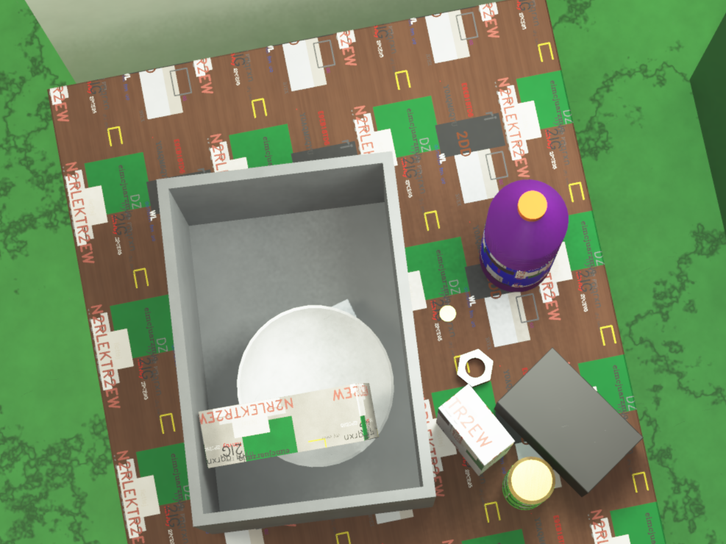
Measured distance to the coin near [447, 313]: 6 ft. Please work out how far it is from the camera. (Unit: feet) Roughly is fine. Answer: 6 ft
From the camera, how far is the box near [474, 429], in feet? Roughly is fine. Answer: 6 ft
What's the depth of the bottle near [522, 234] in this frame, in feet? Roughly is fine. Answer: 5 ft
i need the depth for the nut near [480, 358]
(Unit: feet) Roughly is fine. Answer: 6 ft
